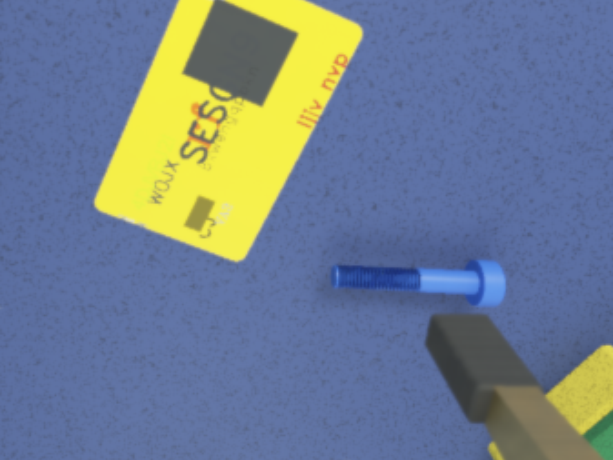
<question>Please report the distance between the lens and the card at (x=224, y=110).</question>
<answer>20.5 cm</answer>
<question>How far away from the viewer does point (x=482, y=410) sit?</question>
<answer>10.6 cm</answer>
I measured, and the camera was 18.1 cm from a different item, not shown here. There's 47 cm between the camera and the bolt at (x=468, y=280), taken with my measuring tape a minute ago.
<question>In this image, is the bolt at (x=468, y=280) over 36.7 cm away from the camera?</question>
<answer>Yes</answer>
